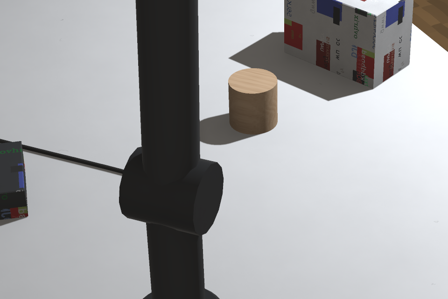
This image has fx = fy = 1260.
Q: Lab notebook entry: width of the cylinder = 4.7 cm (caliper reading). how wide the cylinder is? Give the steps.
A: Physical span = 4.7 cm, as given
So the width is 4.7 cm.
